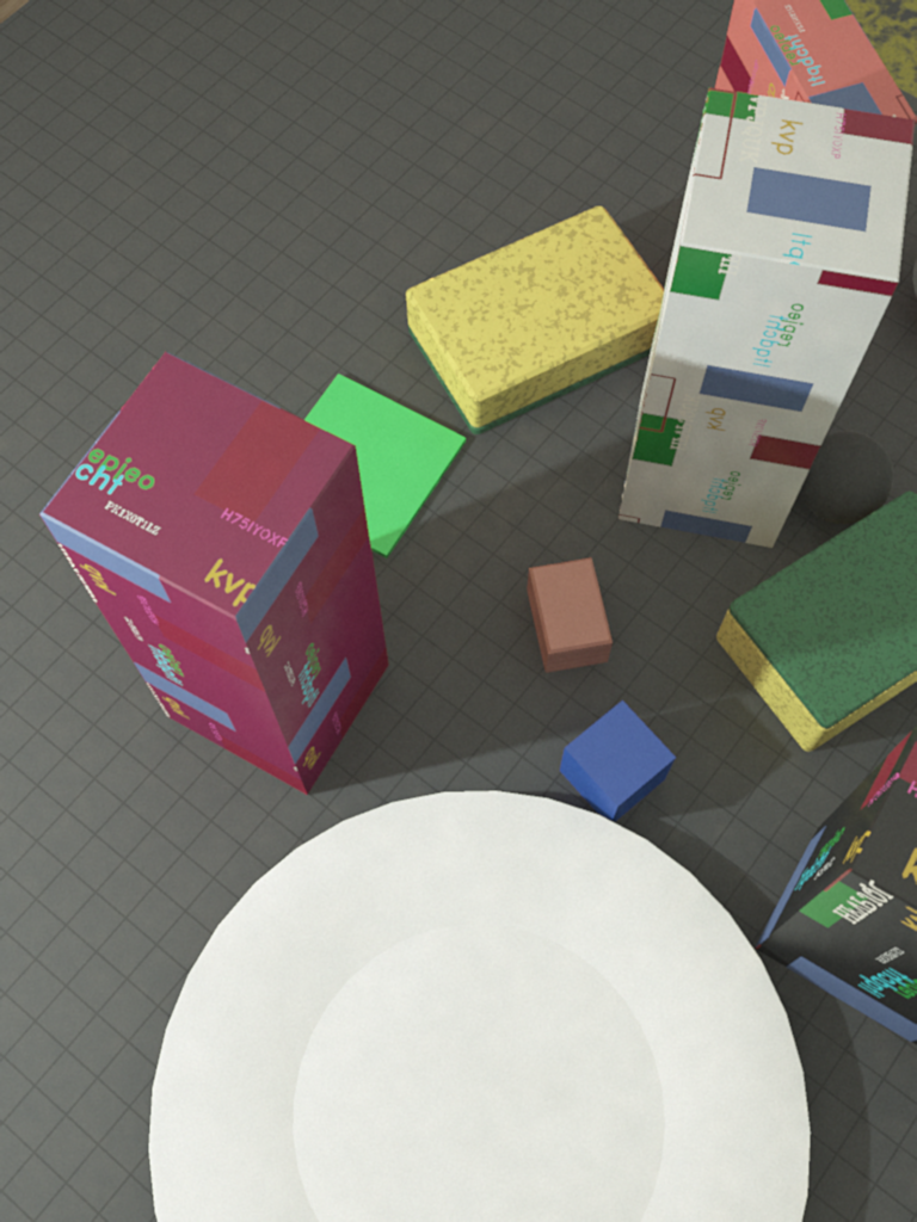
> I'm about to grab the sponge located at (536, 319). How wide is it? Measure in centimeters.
Something like 7.8 centimetres.
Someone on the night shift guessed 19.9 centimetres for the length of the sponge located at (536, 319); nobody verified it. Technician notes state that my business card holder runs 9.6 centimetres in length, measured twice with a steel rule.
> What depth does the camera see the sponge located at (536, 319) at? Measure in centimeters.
It's roughly 64.1 centimetres from the lens.
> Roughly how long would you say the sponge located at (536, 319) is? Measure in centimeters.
It's 11.6 centimetres long.
